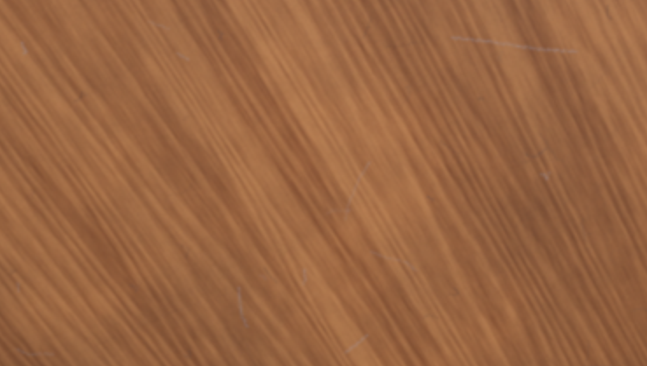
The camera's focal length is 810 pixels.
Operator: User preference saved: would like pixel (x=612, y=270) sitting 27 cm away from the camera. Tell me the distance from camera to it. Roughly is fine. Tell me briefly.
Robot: Somewhere near 35 cm.
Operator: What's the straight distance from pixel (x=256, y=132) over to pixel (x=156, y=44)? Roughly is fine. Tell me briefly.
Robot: Approximately 5 cm.
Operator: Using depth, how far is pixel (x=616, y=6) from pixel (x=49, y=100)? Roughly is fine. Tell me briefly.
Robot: The distance is about 21 cm.
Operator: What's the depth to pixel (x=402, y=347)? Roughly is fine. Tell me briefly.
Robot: 35 cm or so.
